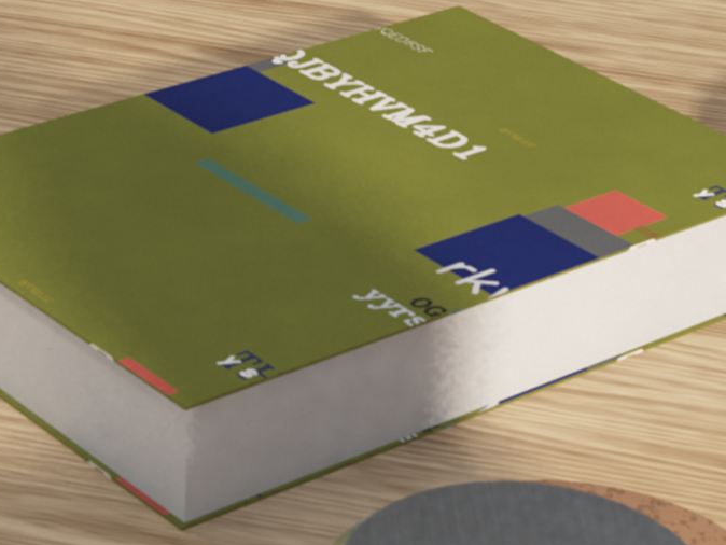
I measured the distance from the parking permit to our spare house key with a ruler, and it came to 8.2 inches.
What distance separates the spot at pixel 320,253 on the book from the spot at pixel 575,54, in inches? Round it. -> 10 inches
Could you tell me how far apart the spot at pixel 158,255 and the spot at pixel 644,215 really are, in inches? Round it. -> 5 inches
